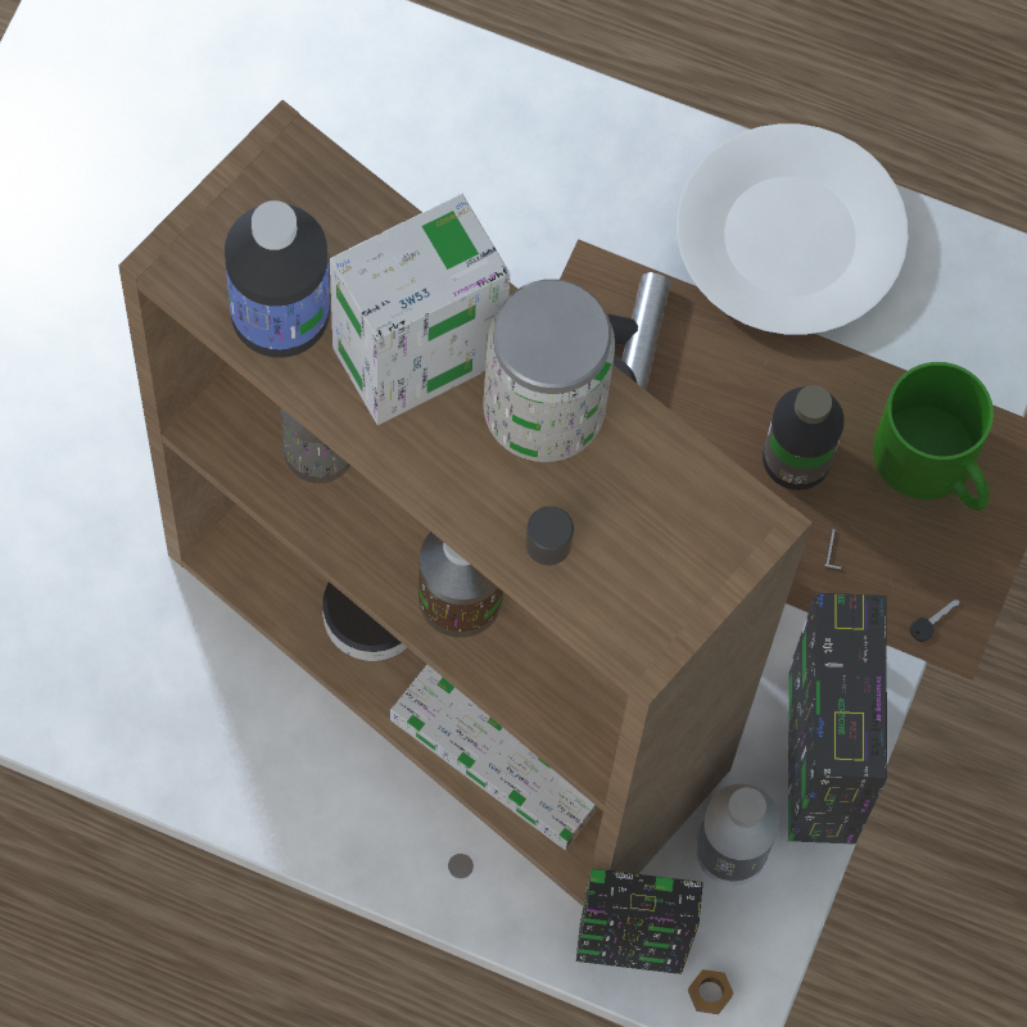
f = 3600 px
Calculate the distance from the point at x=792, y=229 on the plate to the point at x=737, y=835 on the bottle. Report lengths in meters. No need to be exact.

0.6 m.

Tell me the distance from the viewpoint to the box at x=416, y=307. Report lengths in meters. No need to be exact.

2.4 m.

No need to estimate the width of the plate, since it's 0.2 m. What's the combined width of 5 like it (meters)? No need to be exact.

1 m.

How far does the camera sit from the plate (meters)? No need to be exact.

3.2 m.

